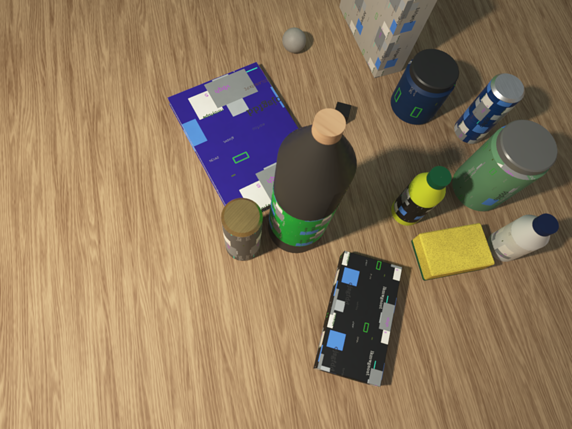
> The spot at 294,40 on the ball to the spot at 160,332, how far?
53.3 cm.
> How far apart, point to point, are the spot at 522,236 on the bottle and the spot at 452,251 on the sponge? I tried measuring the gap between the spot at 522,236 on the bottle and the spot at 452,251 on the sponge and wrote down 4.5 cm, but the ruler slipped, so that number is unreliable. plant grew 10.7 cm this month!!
9.8 cm.
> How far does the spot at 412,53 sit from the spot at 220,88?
37.1 cm.
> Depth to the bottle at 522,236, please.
63.7 cm.
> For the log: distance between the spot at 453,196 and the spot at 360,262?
21.8 cm.
